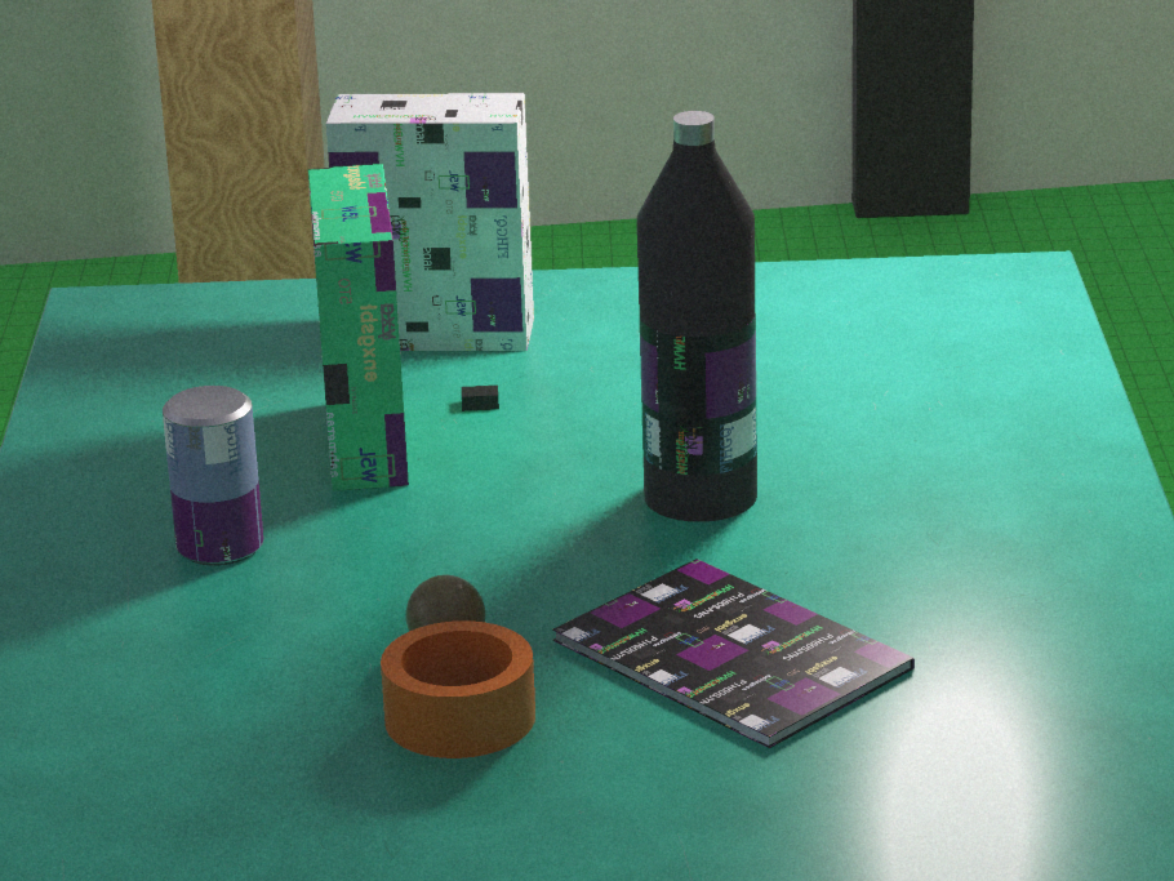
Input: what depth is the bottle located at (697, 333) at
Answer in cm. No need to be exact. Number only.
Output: 245
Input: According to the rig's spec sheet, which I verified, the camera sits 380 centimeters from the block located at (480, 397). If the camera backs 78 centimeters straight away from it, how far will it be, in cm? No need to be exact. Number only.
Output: 458
